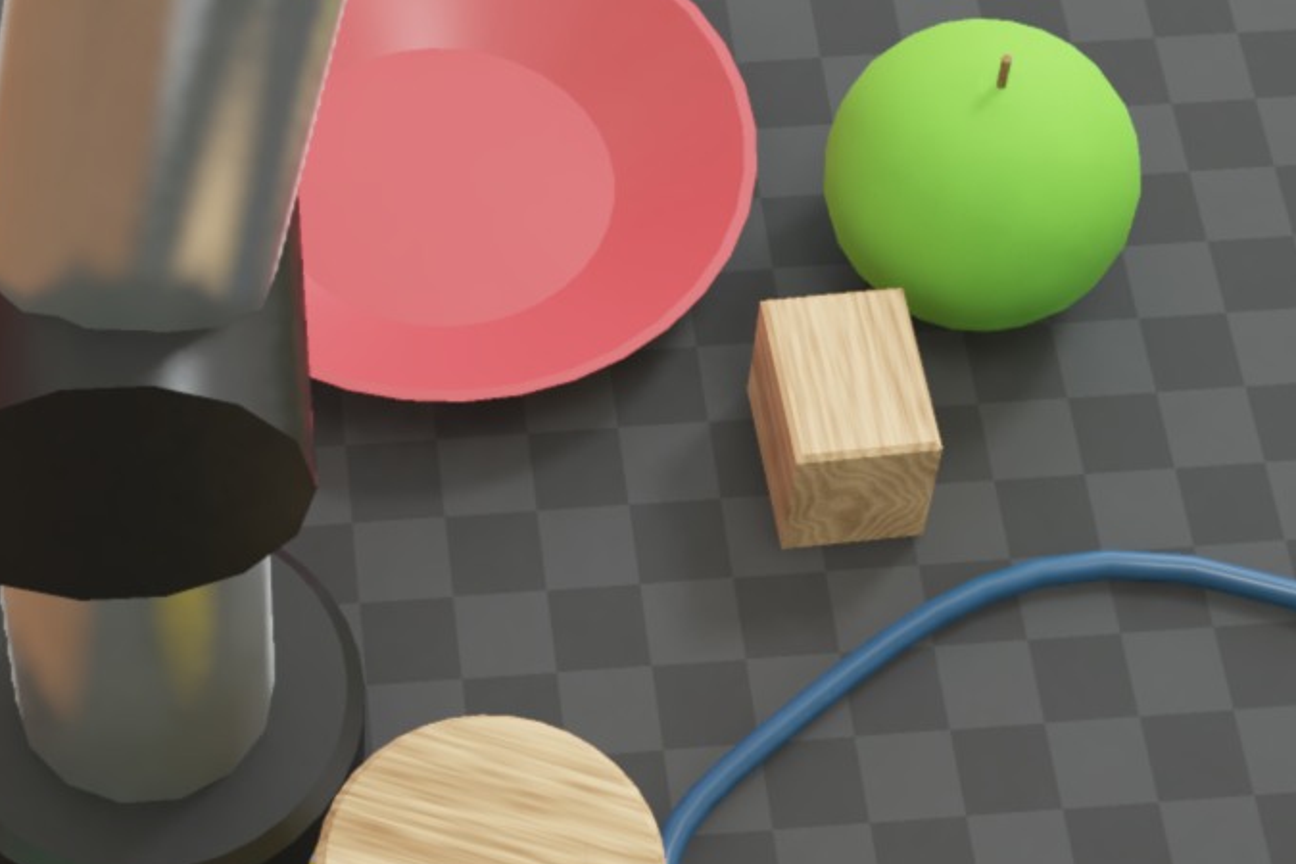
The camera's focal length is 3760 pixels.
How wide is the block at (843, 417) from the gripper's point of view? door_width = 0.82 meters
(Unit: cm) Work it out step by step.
Distance ≈ 88.1 cm
Edge pixels: (759, 435), (928, 399)
Apparent size = √((928 − 759)² + (435 − 399)²) = 173 px
Real size = distance × apparent size ÷ focal length = 88.1 × 173 ÷ 3760 = 4.1 cm
